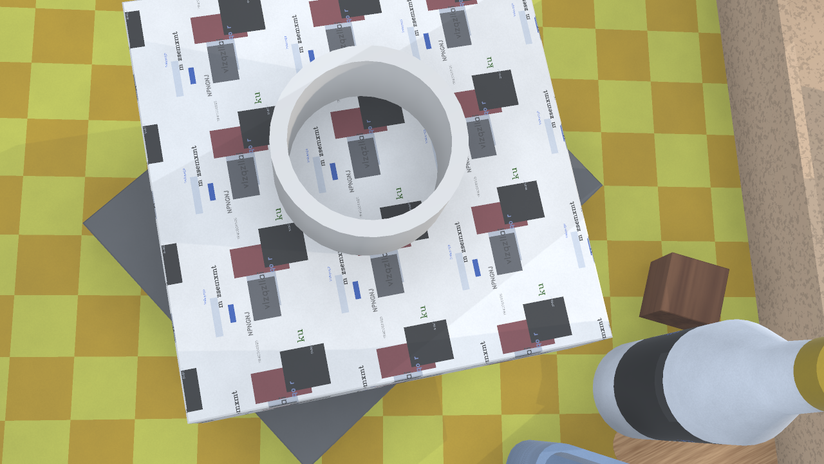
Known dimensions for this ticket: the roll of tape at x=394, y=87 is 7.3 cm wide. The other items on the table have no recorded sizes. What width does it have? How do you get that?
Real span ~ 7.3 cm (your figure)
No estimate is needed, so the answer is 7.3 cm.
